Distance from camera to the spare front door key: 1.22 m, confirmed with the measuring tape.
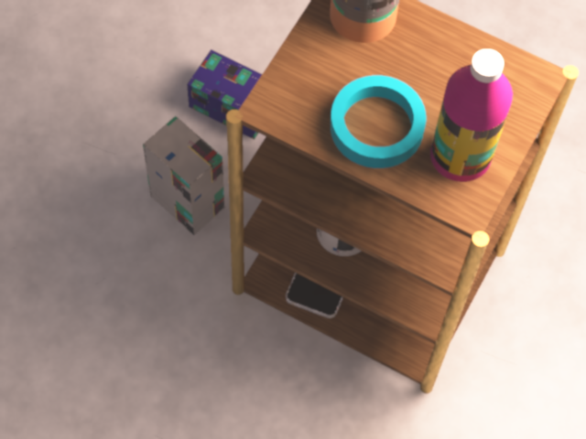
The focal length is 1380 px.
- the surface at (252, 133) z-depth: 2.06 m
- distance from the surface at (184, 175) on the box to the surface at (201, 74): 0.23 m
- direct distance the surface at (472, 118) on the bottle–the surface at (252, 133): 0.73 m
